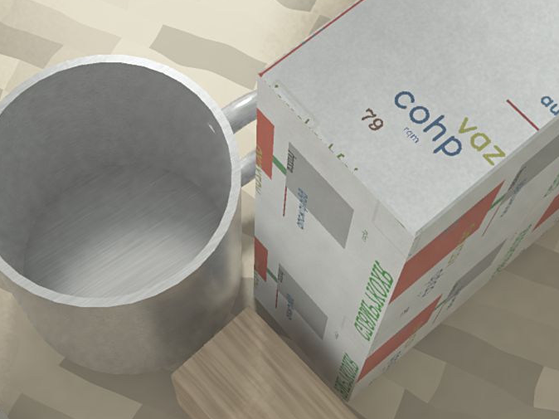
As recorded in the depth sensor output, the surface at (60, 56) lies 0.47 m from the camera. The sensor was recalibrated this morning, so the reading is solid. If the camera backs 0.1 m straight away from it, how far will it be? 0.57 m
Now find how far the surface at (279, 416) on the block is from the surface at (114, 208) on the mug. Roughly 0.121 m
